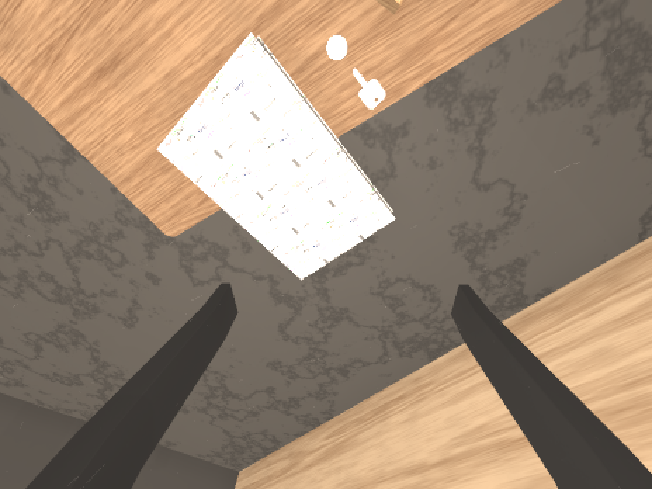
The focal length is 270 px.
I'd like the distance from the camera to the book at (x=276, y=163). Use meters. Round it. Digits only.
0.3

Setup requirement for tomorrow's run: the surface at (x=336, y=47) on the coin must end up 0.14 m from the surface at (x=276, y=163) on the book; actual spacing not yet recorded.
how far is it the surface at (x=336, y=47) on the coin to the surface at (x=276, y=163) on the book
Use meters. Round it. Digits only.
0.13

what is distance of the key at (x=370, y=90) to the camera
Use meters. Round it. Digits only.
0.27

